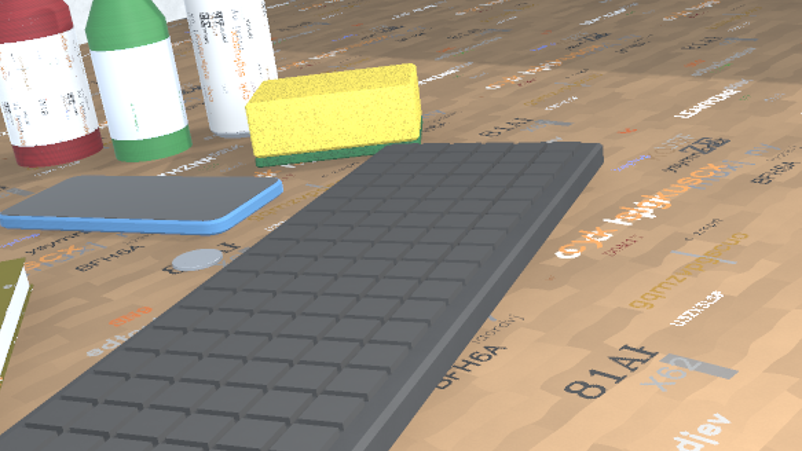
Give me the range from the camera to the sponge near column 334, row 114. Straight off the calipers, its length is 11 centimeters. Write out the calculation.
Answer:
Physical size = 11.0 cm, as given
Endpoints: (250, 125), (420, 105)
Apparent size = √((420 − 250)² + (125 − 105)²) = 171 px
Focal length ≈ 1100 px
Distance from the camera = focal length × physical size ÷ apparent size = 1100 × 11.0 ÷ 171 = 70.8 cm
